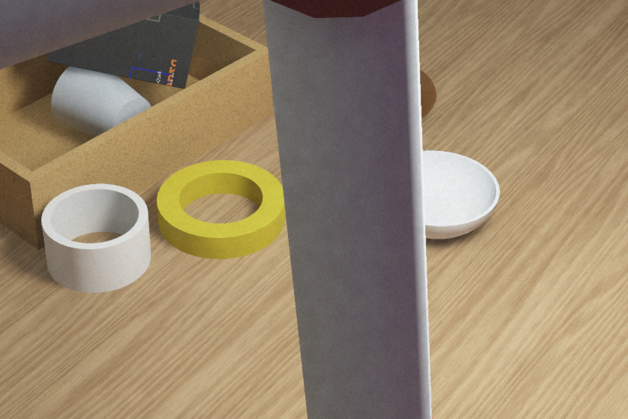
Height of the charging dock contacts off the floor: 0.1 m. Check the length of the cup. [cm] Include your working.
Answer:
Depth ~ 134.4 cm
Endpoints: (54, 87), (133, 116)
Apparent span = sqrt((133 - 54)**2 + (116 - 87)**2) = 84 px
Focal length ~ 1410 px
Real span = depth * apparent span / focal length = 134.4 * 84 / 1410 = 8.0 cm
